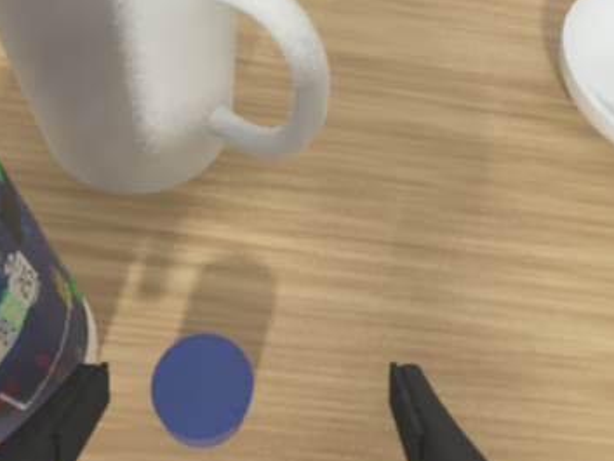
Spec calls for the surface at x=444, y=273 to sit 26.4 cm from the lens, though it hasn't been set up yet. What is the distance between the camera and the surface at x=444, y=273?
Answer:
22 cm
